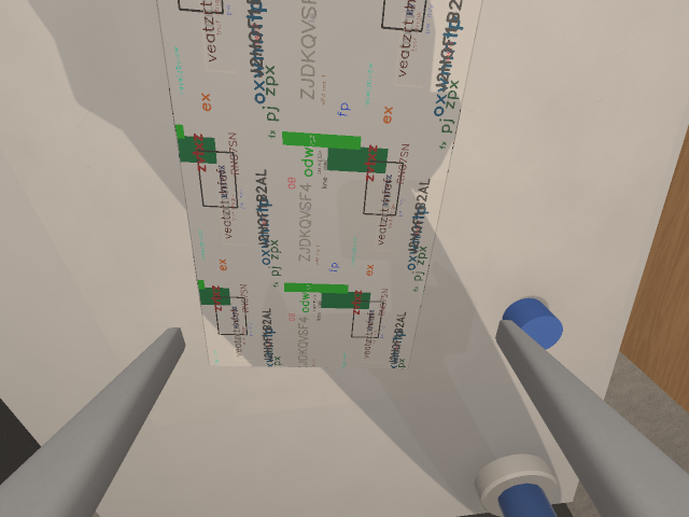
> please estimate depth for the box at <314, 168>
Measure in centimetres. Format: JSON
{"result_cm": 15.5}
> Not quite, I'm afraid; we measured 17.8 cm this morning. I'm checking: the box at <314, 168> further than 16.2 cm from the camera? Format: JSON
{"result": true}
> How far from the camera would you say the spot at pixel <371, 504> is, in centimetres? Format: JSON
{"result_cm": 48.9}
